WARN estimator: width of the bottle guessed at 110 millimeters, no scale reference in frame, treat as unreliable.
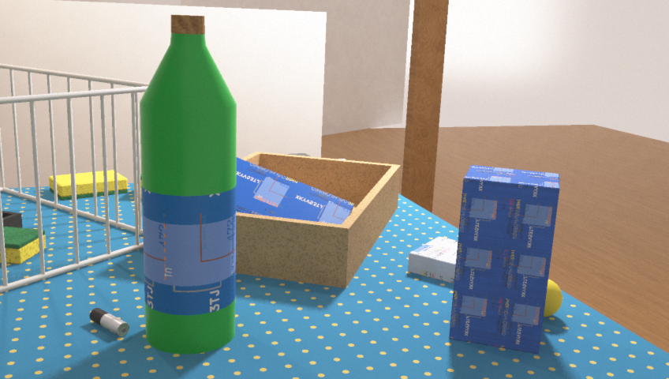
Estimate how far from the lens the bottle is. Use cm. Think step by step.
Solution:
Real size ~ 8.4 cm
Edges: (142, 184), (235, 184)
Apparent size = 235 - 142 = 93 px
Focal length ~ 690 px
Depth = focal length * real size / apparent size = 690 * 8.4 / 93 = 62.3 cm
